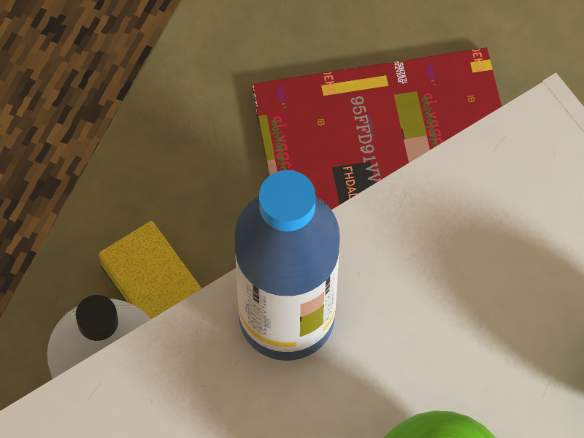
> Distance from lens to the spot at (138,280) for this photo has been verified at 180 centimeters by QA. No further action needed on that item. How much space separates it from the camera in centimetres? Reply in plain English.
No need to estimate: it's 180 centimeters.
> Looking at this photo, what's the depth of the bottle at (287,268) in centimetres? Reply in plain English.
110.9 centimeters.
